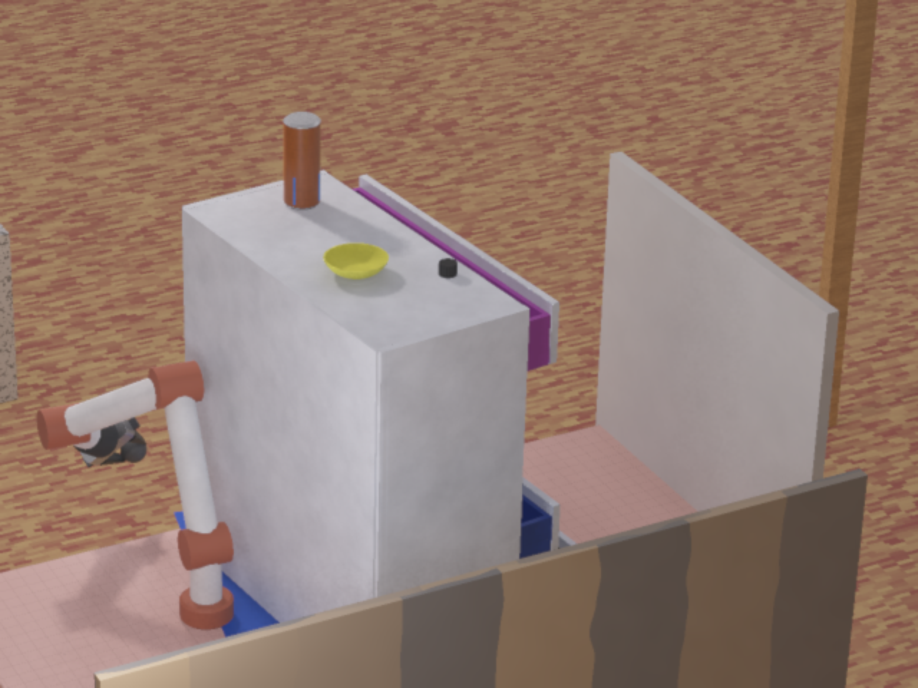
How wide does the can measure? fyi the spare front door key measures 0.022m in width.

0.05m

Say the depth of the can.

4.21m

